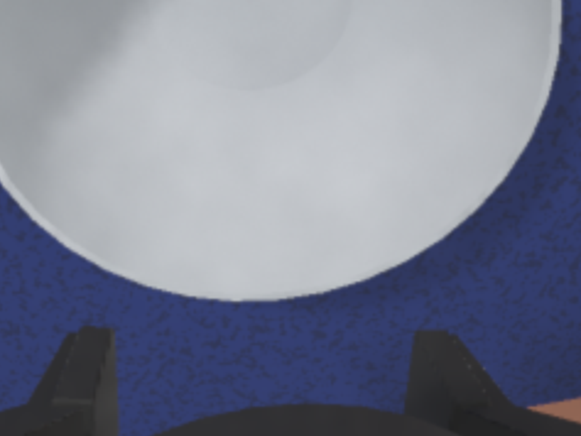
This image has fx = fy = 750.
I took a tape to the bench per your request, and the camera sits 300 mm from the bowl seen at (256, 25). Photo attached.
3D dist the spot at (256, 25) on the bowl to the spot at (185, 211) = 83 mm
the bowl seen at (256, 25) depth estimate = 300 mm
